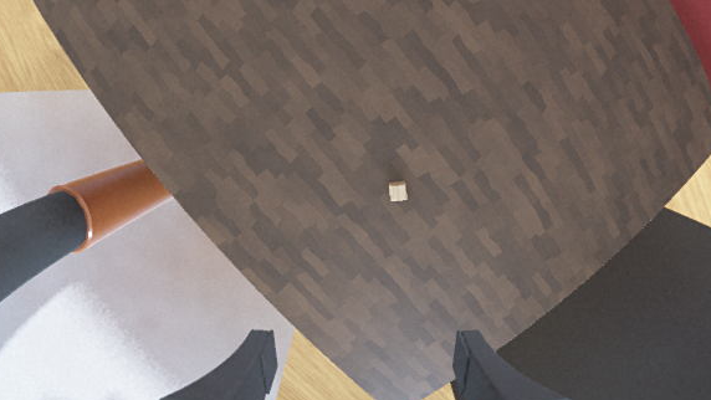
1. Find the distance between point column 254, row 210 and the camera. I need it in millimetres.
about 425 millimeters
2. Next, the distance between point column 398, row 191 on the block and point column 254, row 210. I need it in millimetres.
about 156 millimeters
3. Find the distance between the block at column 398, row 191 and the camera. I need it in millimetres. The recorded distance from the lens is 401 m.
401 m can't be right. It looks like about 401 millimeters.
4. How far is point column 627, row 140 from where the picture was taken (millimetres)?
about 398 millimeters
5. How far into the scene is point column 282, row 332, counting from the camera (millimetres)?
about 1021 millimeters
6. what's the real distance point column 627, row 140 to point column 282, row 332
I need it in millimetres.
about 914 millimeters
